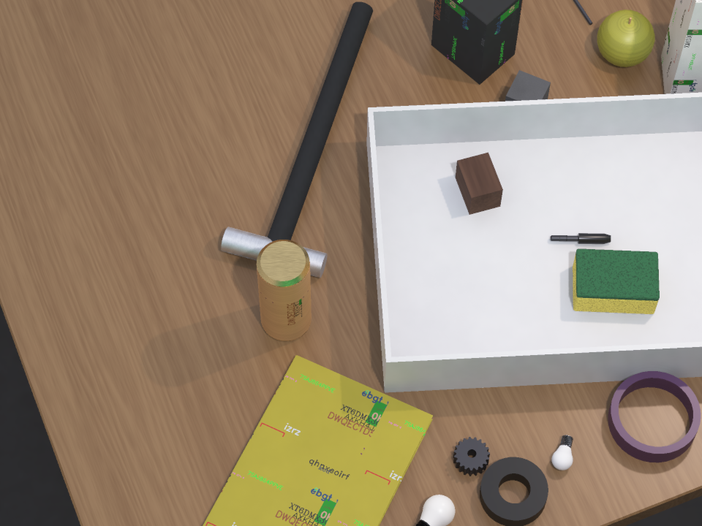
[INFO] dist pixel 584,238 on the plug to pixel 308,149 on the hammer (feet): 1
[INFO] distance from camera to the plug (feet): 6.8
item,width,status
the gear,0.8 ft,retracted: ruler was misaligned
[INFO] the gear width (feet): 0.1
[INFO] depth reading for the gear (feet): 6.4
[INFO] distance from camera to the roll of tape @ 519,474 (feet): 6.4
